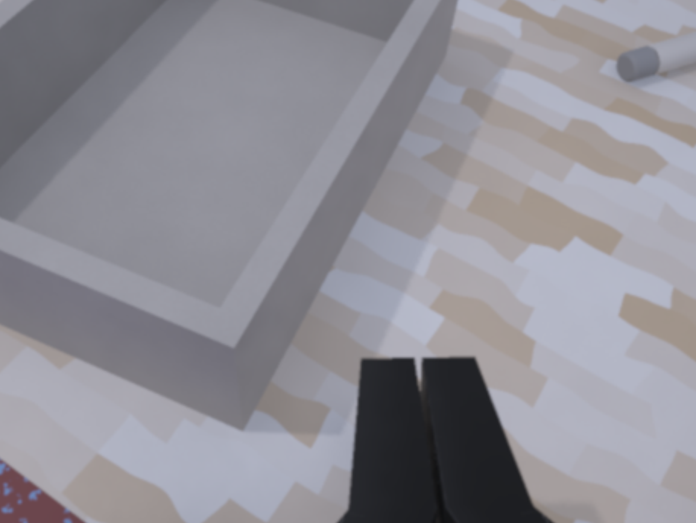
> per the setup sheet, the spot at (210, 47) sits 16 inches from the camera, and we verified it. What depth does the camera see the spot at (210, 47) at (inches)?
Using the given value, 16 inches.
